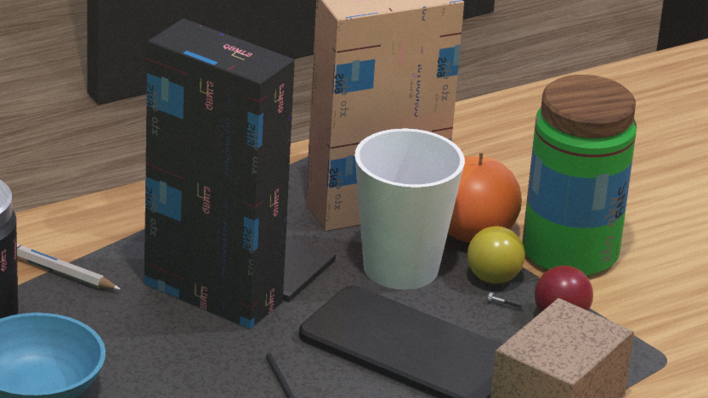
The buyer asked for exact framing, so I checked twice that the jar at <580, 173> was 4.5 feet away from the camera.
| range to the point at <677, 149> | 5 feet |
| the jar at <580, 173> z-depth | 4.5 feet |
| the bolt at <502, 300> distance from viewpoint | 4.5 feet |
